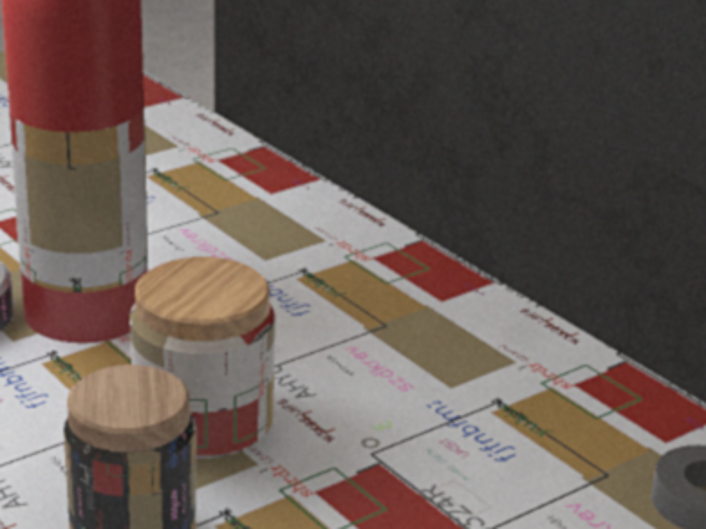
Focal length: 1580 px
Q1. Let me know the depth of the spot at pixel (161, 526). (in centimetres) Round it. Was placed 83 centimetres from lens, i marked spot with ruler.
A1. 83 centimetres

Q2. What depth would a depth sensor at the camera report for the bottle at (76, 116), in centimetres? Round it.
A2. 97 centimetres

